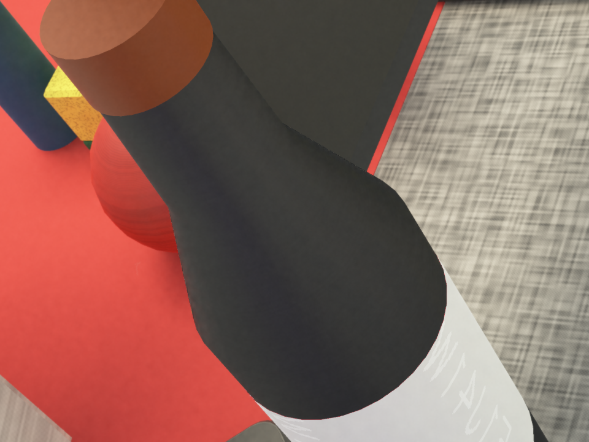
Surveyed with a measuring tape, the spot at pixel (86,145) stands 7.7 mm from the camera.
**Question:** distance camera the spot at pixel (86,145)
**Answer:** 7.7 mm can't be right. It looks like about 614 mm.

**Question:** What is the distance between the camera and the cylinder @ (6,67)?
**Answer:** about 590 mm

